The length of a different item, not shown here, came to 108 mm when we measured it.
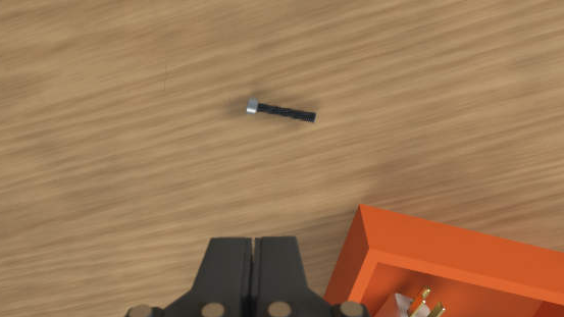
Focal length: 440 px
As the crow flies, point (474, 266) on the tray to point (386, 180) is 61 mm.
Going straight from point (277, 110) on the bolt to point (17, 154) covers 148 mm.
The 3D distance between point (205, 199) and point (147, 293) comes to 83 mm.
